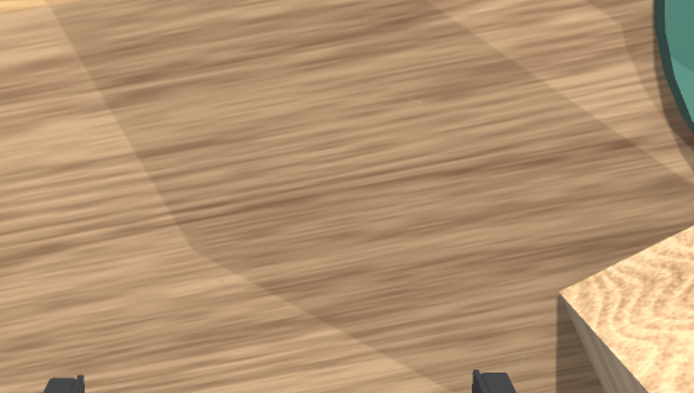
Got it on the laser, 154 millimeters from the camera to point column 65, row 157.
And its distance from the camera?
154 millimeters
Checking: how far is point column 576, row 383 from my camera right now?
approx. 179 millimeters
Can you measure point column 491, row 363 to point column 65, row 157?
approx. 87 millimeters
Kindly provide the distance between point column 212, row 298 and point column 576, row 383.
approx. 72 millimeters
